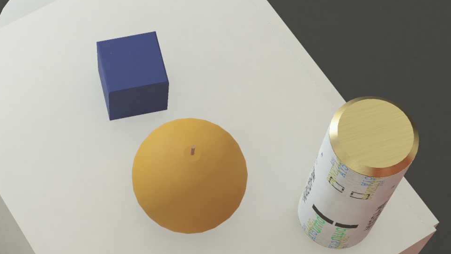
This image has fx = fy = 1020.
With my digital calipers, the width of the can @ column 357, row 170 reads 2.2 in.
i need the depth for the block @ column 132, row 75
31.1 in

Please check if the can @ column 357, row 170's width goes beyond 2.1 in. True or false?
True

